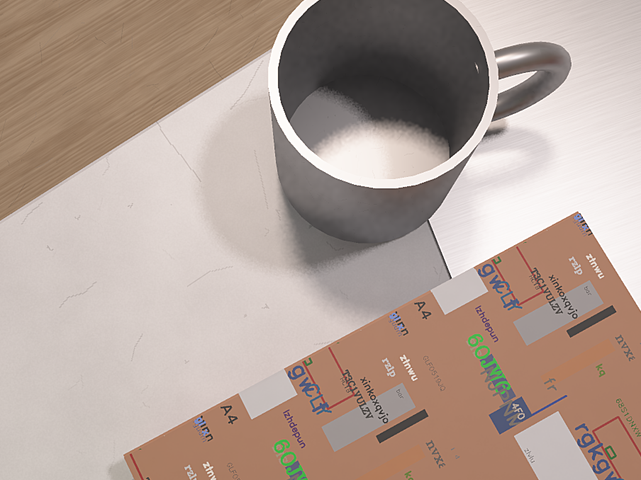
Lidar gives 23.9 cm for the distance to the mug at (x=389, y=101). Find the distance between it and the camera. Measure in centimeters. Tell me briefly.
According to the information above, 23.9 centimeters.
